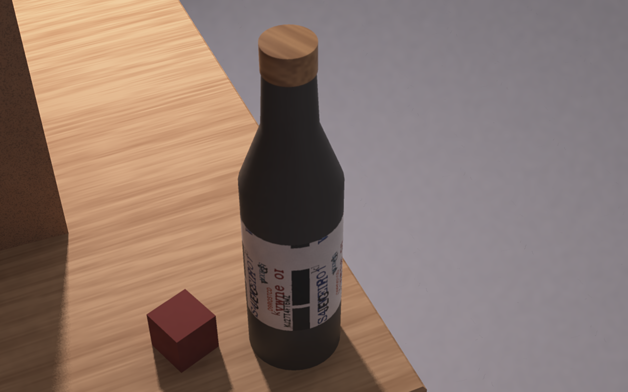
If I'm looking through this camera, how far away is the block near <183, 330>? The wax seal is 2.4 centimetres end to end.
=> 62.2 centimetres
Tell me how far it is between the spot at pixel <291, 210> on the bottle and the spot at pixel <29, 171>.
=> 22.6 centimetres
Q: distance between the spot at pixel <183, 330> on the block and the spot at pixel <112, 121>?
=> 25.7 centimetres
